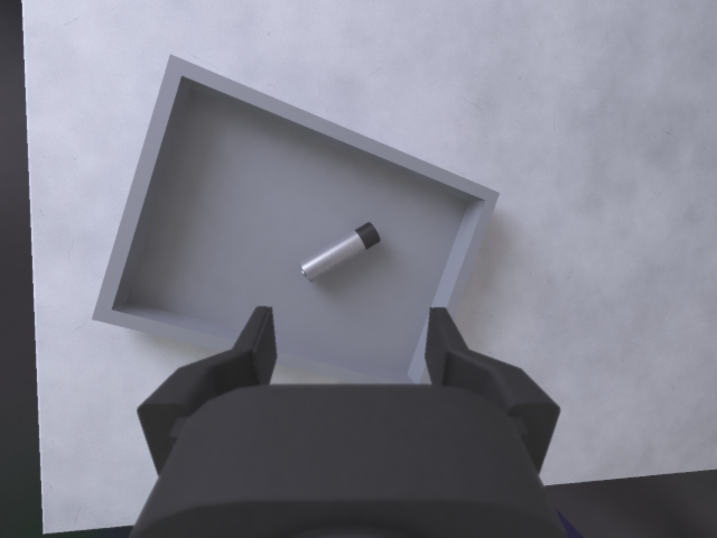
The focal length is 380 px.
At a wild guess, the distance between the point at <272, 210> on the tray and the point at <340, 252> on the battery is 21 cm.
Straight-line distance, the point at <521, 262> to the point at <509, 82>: 12 cm.
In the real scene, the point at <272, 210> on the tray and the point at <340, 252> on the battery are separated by 5 cm, point to point.
